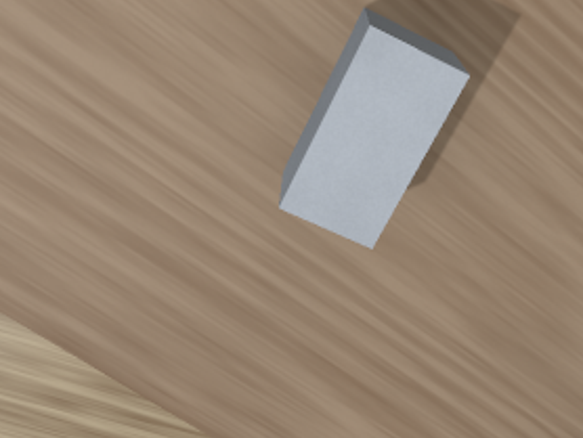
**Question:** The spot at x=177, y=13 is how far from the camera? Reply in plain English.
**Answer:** It's roughly 7.4in from the lens.

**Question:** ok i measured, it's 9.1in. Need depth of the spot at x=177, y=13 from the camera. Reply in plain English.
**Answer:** 9.1in from the camera.

